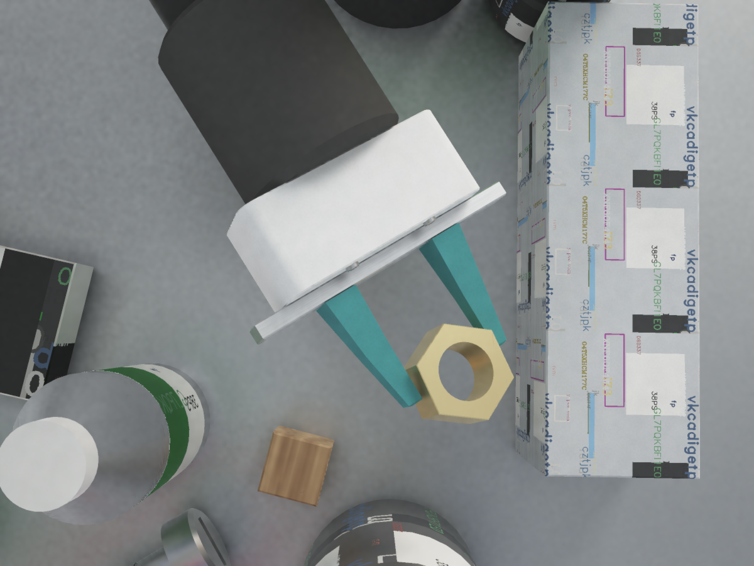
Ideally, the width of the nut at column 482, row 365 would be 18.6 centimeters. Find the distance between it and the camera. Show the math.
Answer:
Physical size: about 3.9 cm
Endpoints: (404, 367), (512, 379)
Apparent size = sqrt((512 - 404)^2 + (379 - 367)^2) = 109 px
Focal length: about 860 px
Depth = focal length * physical size / apparent size = 860 * 3.9 / 109 = 30.8 cm
